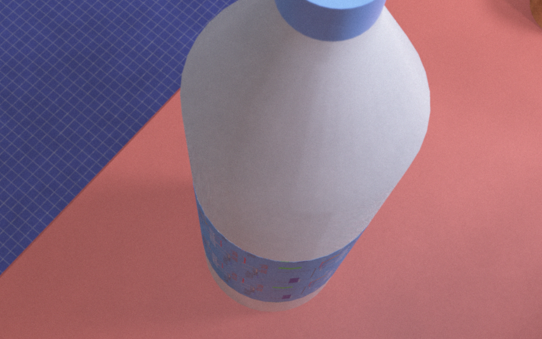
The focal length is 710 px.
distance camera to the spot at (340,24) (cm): 17.8
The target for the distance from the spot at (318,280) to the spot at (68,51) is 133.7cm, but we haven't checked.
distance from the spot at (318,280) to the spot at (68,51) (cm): 127
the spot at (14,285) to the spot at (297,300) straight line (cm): 18
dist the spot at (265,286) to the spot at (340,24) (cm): 21.6
